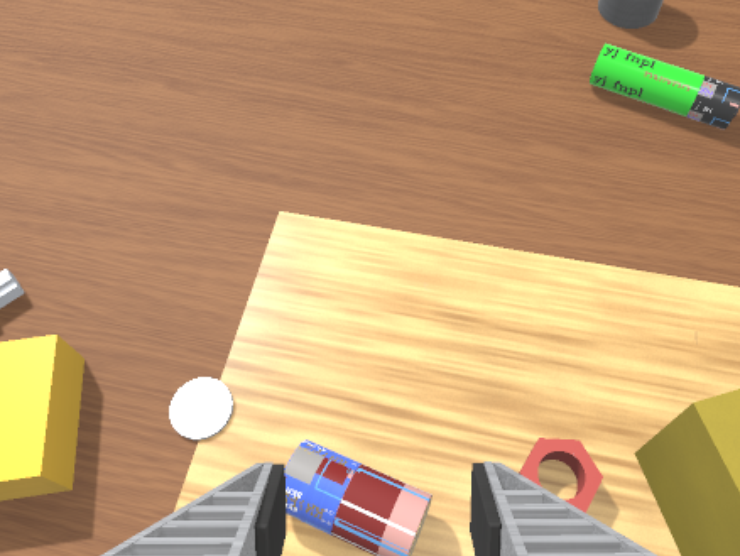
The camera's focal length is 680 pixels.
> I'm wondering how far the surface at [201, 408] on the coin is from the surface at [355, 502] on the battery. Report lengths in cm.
8
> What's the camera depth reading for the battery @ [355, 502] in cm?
23
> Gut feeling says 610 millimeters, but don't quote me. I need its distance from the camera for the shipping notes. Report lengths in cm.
23
